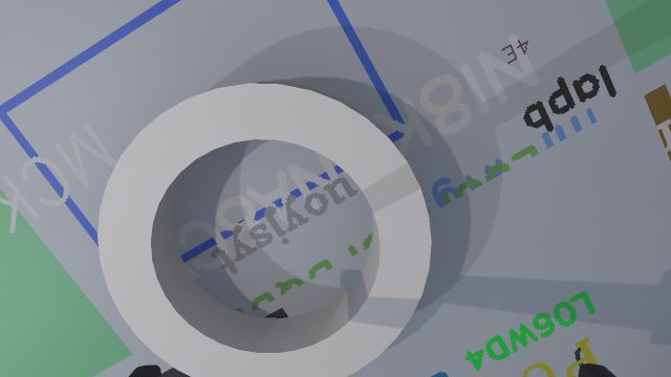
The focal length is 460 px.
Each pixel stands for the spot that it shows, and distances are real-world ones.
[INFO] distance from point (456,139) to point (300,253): 0.073 m
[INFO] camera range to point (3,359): 0.189 m
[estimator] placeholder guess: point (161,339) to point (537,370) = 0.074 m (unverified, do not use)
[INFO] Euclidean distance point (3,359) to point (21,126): 0.097 m
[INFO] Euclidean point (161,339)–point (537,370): 0.151 m
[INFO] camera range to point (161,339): 0.162 m
